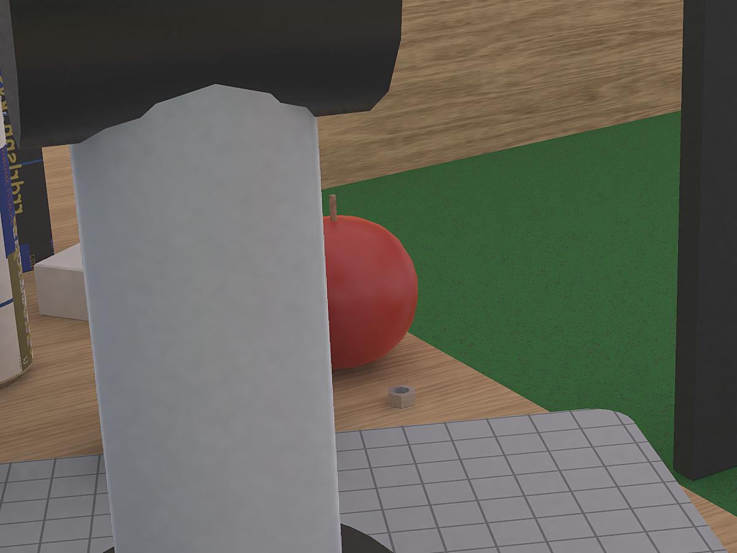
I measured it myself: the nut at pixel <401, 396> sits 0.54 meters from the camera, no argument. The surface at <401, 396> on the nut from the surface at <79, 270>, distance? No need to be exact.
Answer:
Roughly 0.17 meters.
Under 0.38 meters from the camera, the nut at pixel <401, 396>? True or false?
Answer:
False.
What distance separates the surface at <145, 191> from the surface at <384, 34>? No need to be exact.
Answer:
Roughly 0.06 meters.
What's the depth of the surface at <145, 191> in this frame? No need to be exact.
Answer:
Roughly 0.3 meters.
